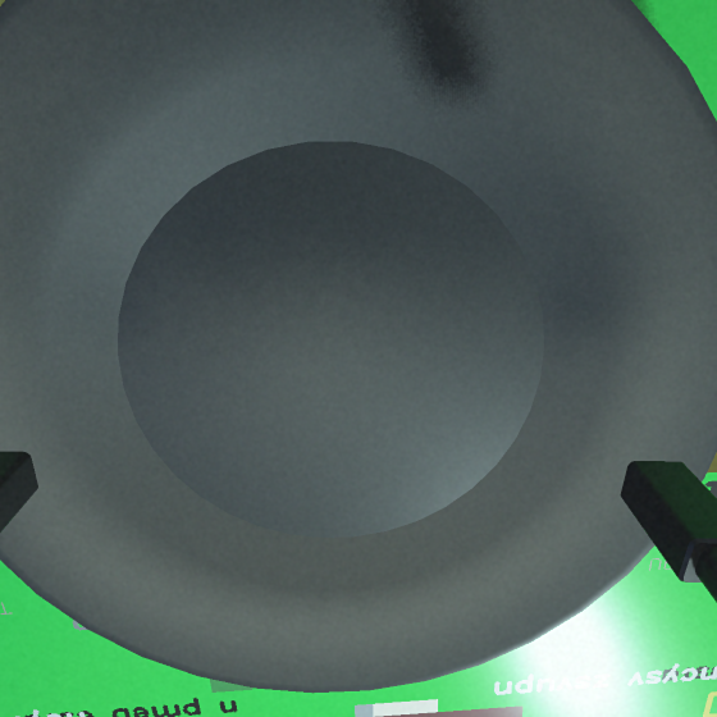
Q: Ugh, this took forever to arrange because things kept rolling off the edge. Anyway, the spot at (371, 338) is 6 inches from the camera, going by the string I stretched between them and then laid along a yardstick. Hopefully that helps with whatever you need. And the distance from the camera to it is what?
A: You said it's 6 inches.
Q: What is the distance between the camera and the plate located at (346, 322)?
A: The camera is 5.9 inches from the plate located at (346, 322).
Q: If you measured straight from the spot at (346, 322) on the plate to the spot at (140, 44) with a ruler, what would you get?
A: Straight line: 3 inches.
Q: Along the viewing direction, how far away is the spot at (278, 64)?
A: 4.8 inches from the camera.
